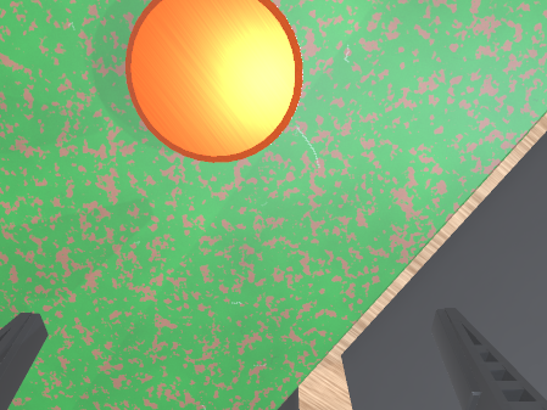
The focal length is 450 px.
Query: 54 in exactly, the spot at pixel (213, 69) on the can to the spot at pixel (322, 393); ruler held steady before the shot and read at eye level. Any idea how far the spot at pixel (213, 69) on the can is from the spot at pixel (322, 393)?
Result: 54 in
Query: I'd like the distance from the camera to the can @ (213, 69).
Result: 11.3 in
